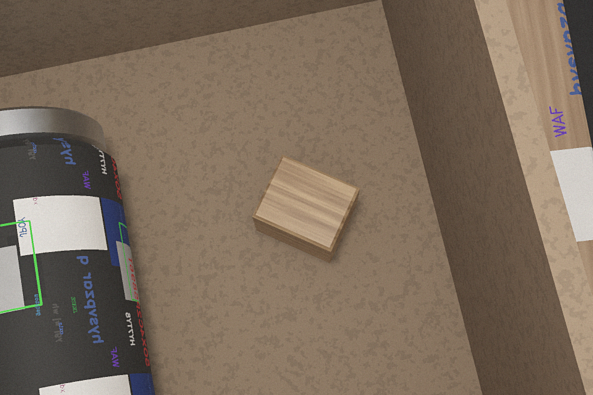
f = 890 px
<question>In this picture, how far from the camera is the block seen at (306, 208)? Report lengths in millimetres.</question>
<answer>419 millimeters</answer>
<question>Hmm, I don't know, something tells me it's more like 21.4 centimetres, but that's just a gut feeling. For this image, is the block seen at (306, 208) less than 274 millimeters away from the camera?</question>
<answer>no</answer>
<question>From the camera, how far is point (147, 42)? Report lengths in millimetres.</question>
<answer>471 millimeters</answer>
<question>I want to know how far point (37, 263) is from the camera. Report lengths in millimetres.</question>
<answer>362 millimeters</answer>
